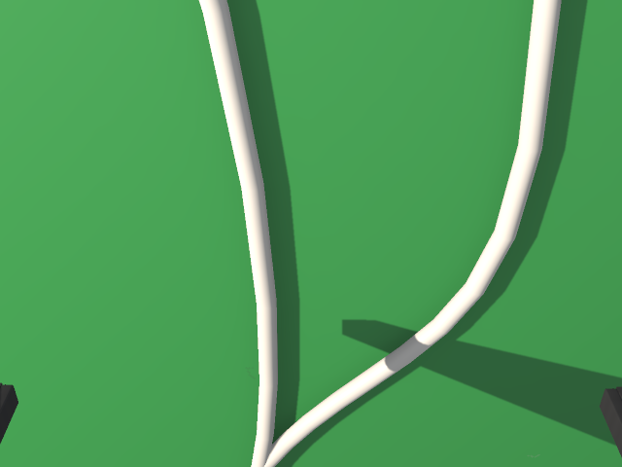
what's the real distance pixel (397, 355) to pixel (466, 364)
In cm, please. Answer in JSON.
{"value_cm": 1.9}
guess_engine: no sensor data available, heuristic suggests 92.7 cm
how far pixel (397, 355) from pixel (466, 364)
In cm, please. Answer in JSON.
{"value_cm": 1.9}
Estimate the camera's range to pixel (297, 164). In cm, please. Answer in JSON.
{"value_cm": 14.5}
